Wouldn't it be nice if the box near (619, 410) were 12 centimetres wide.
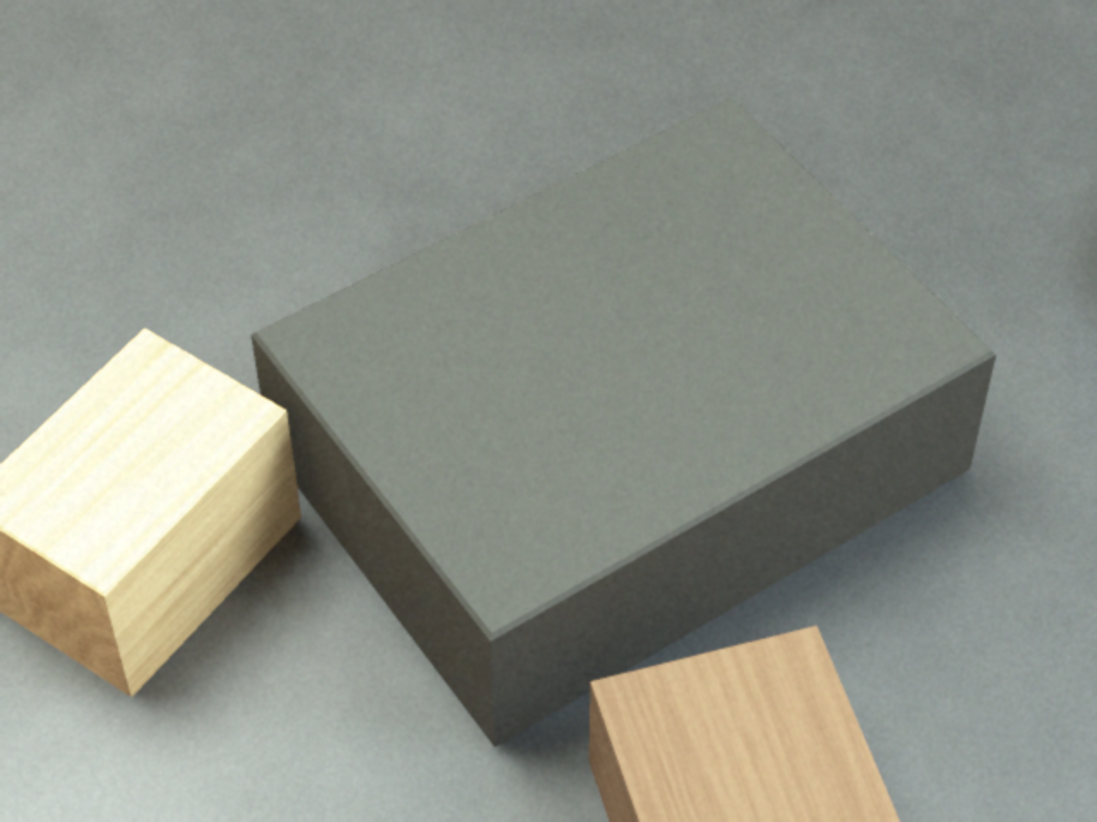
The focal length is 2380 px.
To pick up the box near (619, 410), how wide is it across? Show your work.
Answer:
Depth ≈ 44.2 cm
Edges: (350, 554), (881, 243)
Size in the image = √((881 - 350)² + (554 - 243)²) = 615 px
Real size = depth × size in the image / focal length = 44.2 × 615 / 2380 = 11.4 cm
